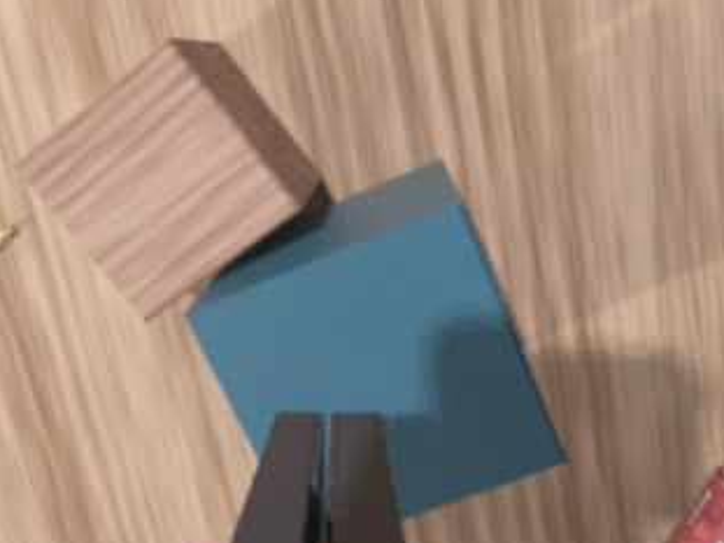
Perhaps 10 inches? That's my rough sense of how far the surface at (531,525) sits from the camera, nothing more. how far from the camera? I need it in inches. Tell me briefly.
Looks like 8.5 inches.
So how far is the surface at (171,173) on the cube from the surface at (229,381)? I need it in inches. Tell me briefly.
Roughly 1.8 inches.
